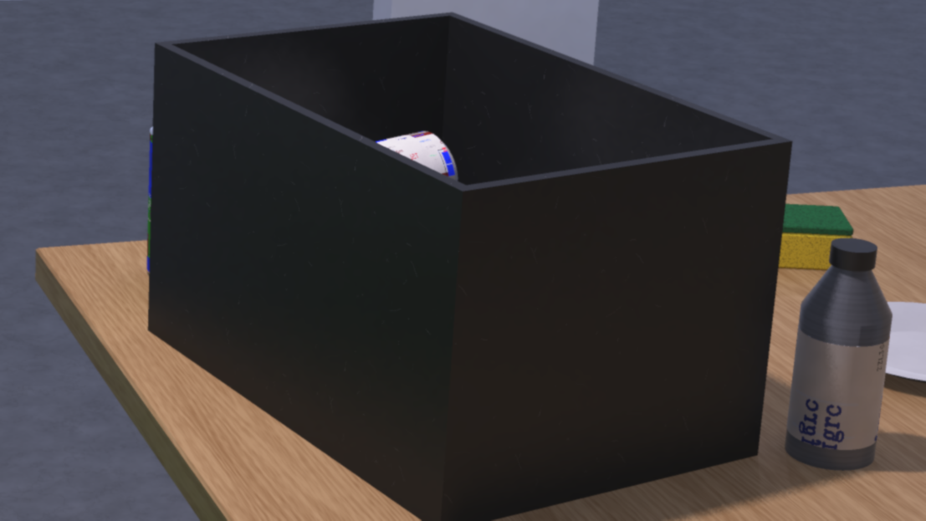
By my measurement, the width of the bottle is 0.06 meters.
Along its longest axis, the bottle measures 0.16 meters.
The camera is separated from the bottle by 1.56 meters.
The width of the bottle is 0.06 meters.
